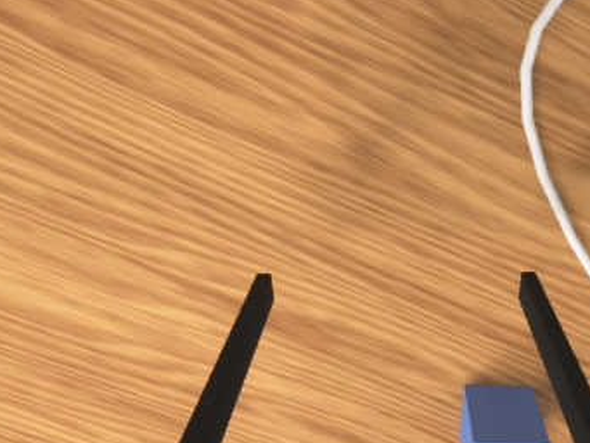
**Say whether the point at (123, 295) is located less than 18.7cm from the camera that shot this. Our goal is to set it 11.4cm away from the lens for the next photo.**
no

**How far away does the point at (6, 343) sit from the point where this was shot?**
25.2cm

